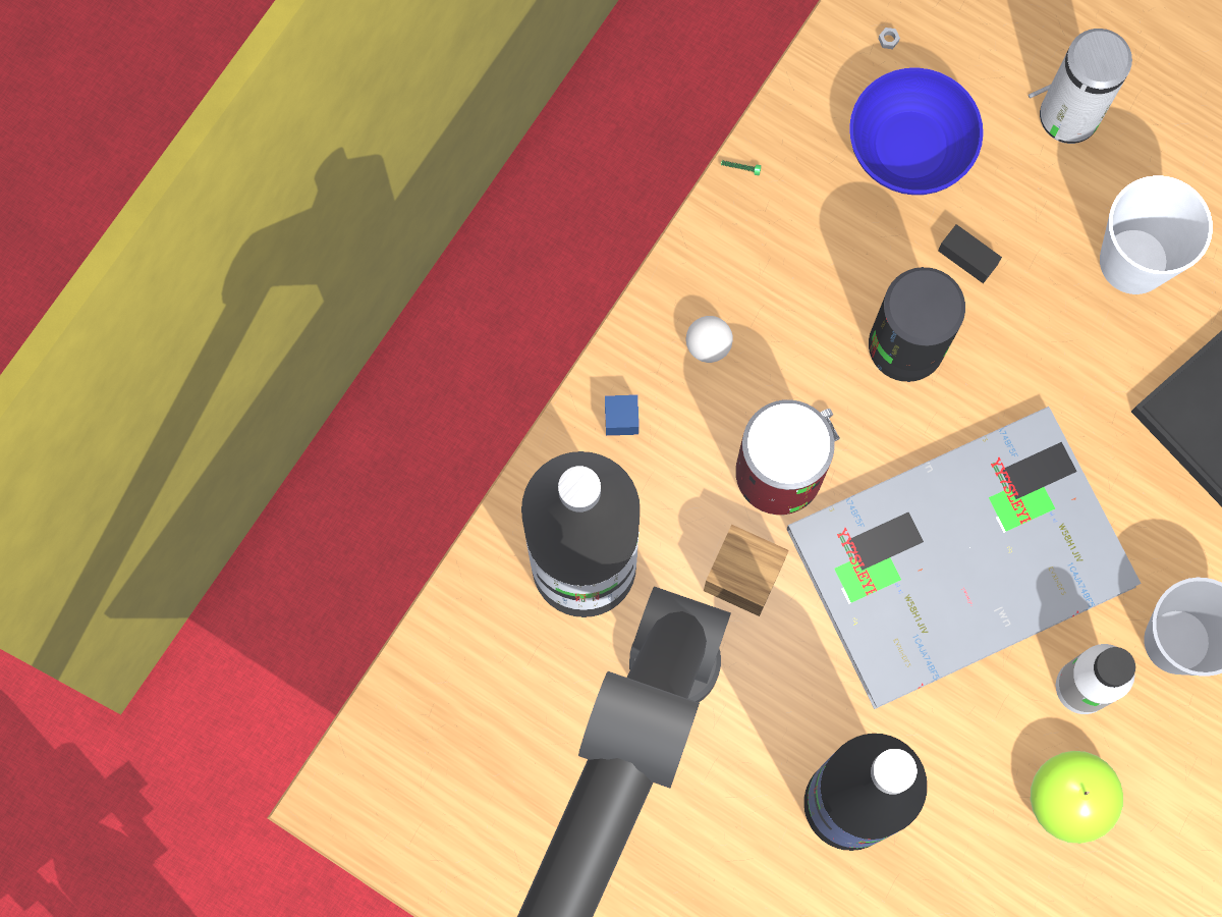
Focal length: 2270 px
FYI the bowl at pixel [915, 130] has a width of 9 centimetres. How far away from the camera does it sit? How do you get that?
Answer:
True size ≈ 9.0 cm (from the question)
Opposite edges: (869, 84), (961, 176)
Size in the image = √((961 - 869)² + (176 - 84)²) = 130 px
Depth = focal length · true size / size in the image = 2270 · 9.0 / 130 = 157.2 cm
